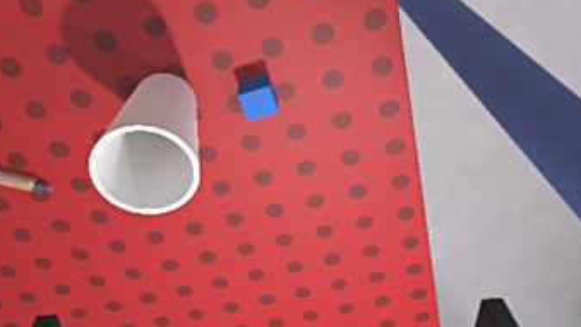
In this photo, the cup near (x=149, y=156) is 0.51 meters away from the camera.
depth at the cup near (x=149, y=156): 0.51 meters
